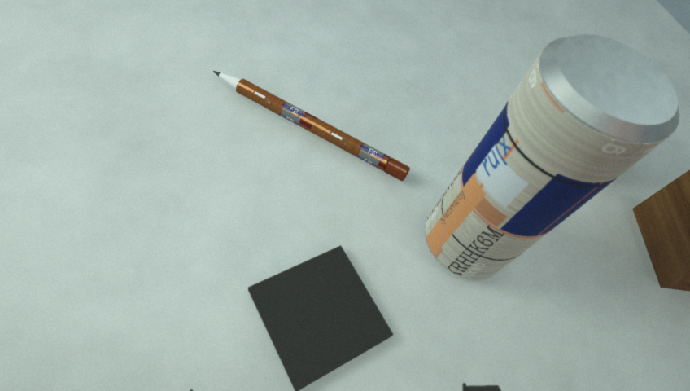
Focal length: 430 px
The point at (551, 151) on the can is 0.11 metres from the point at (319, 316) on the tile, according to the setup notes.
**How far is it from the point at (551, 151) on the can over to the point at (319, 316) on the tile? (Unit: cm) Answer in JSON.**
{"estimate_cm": 11}

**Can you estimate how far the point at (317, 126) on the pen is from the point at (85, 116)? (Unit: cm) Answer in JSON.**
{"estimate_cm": 11.8}

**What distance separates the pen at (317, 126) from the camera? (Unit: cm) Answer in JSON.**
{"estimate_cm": 23.1}

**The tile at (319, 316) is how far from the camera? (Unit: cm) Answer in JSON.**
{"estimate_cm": 18.1}

